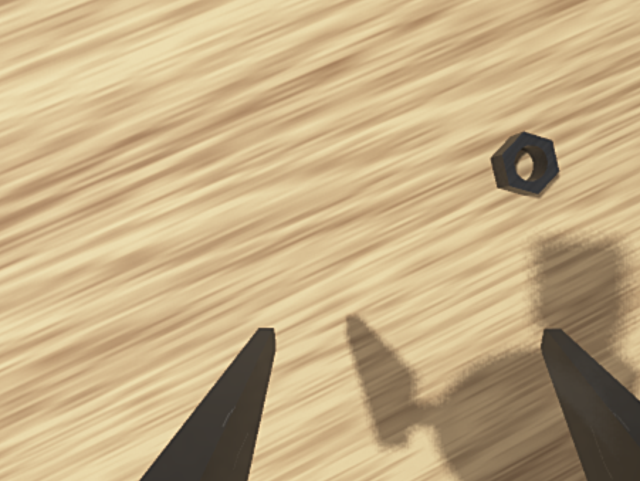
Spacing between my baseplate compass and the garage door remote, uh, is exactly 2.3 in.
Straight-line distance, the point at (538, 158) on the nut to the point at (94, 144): 7.9 in.
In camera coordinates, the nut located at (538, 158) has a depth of 9.4 in.
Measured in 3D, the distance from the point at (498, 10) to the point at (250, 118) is 5 in.
